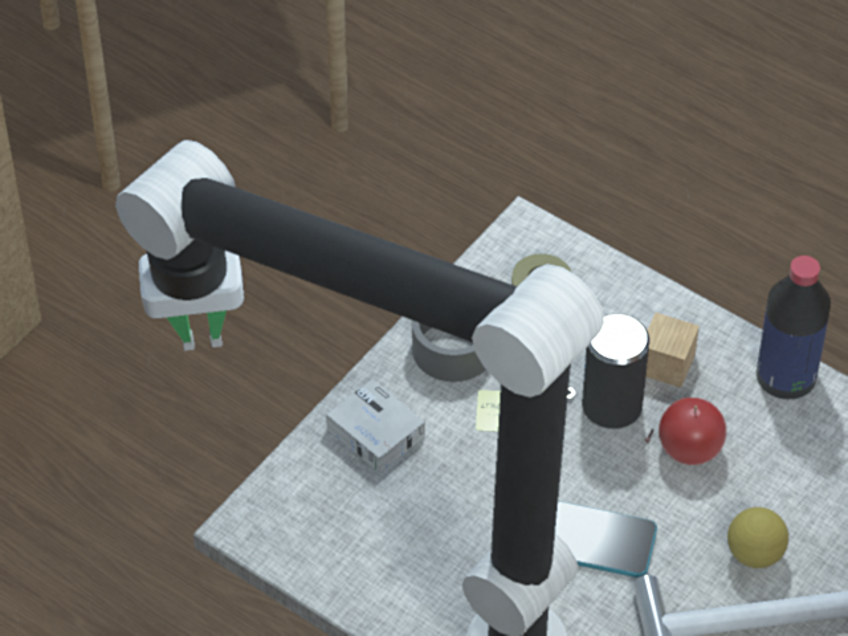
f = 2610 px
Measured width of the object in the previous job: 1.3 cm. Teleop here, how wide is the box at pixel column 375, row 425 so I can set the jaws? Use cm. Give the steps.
Depth ≈ 278.1 cm
Edge pixels: (346, 400), (406, 450)
Size in pixels = √((406 - 346)² + (450 - 400)²) = 78 px
Actual size = depth × size in pixels / focal length = 278.1 × 78 / 2610 = 8.3 cm
